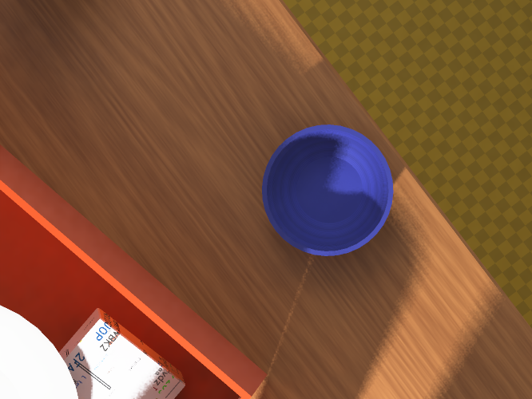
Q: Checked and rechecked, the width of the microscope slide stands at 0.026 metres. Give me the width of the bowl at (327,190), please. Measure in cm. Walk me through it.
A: Distance ~ 119.6 cm
Edge pixels: (262, 190), (392, 190)
Size in pixels = 392 - 262 = 130 px
Focal length ~ 1890 px
Physical size = distance * size in pixels / focal length = 119.6 * 130 / 1890 = 8.2 cm
